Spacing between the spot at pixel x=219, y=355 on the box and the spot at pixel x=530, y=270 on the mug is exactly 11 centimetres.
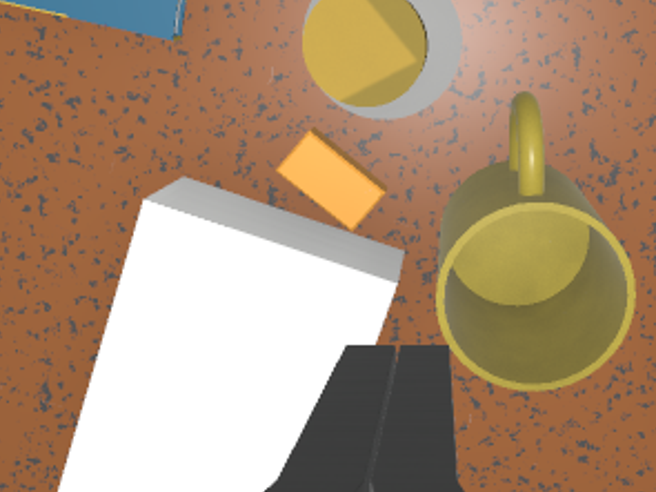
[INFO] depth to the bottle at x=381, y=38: 12.2 centimetres
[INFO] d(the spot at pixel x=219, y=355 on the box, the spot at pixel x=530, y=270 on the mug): 11 centimetres
